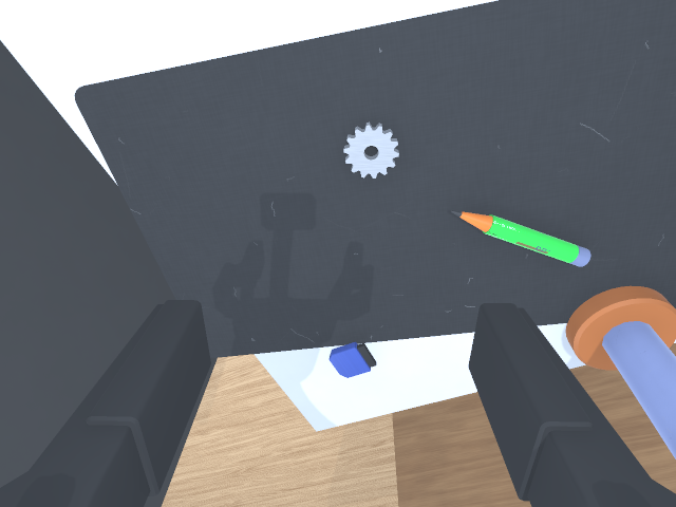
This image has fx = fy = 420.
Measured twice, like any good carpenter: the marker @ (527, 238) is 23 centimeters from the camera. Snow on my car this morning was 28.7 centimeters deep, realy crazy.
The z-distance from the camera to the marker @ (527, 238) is 23 centimeters.
